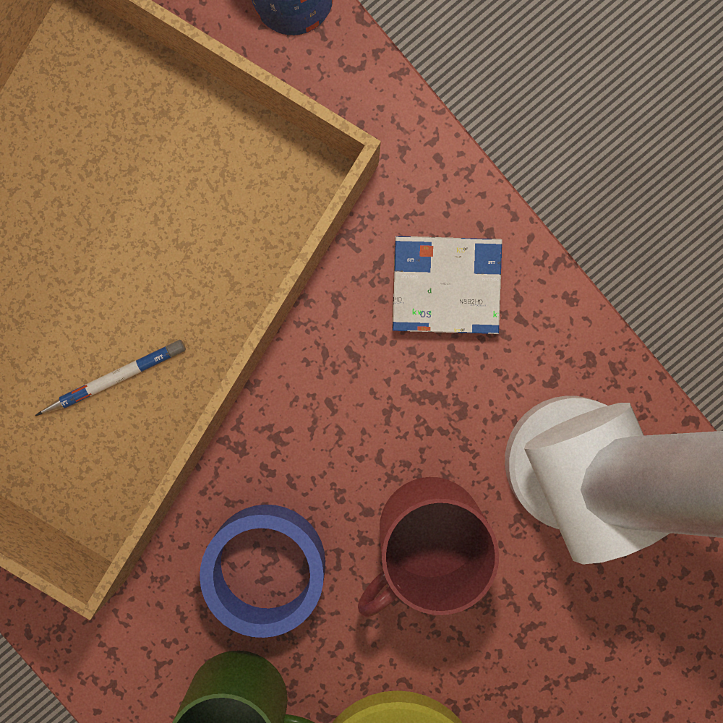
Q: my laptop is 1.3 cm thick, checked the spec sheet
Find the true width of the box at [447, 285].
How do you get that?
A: Depth ≈ 87.5 cm
Endpoints: (393, 283), (500, 286)
Apparent size = √((500 − 393)² + (286 − 283)²) = 107 px
Focal length ≈ 1100 px
Actual size = depth × apparent size / focal length = 87.5 × 107 / 1100 = 8.5 cm
